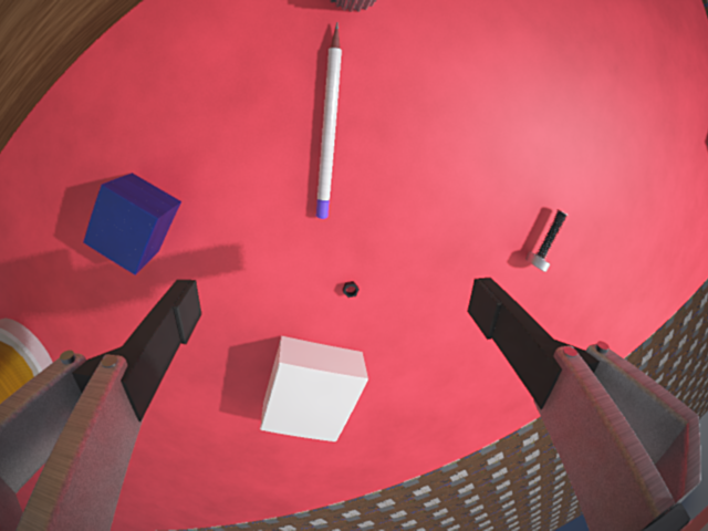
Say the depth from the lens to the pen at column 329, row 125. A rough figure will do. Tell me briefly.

About 7 inches from the camera.

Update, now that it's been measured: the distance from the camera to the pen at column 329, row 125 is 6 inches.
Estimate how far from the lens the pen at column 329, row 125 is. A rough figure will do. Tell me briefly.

From what you told me, 6 inches.

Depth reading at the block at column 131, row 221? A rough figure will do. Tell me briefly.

5 inches from the camera.

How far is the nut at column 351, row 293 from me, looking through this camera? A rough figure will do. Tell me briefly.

8 inches.

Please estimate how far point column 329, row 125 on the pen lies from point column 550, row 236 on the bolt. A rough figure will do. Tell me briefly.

It comes to 6 inches.

